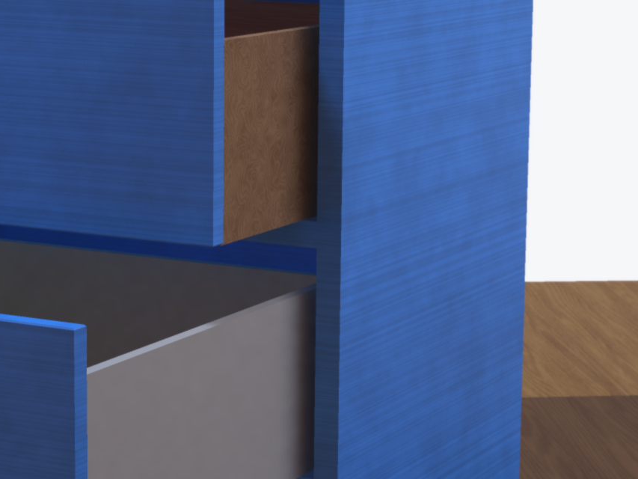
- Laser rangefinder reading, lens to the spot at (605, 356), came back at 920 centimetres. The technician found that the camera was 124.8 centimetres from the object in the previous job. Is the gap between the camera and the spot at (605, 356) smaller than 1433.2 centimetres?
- Yes.
